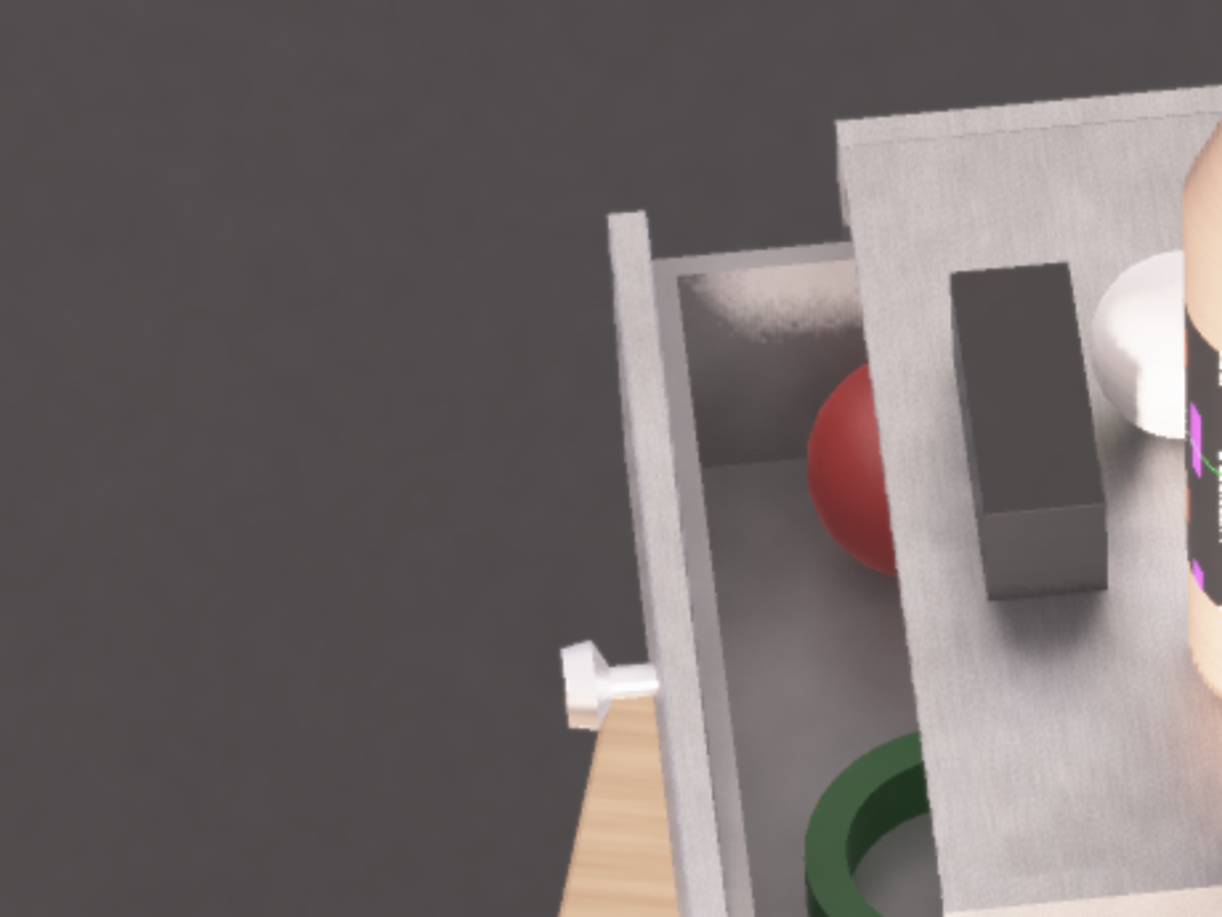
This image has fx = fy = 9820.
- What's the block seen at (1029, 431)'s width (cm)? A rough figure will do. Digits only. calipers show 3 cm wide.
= 3
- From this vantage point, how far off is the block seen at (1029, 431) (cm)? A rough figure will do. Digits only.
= 226
